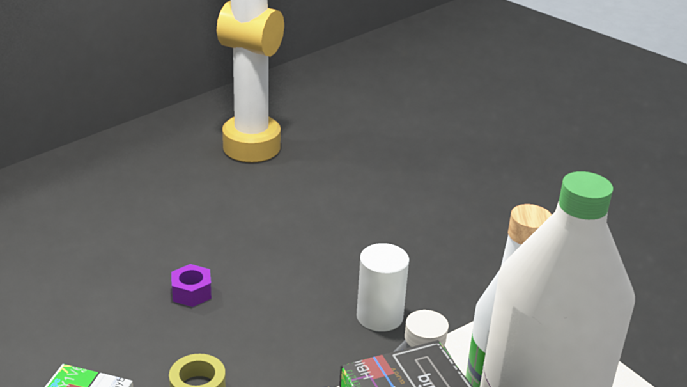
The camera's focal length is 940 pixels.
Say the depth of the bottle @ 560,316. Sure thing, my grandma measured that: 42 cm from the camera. 42 cm.
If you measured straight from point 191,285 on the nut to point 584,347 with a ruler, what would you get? 33.3 cm.
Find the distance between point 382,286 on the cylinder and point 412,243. 12 cm.
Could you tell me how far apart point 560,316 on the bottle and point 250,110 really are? 46.7 cm.
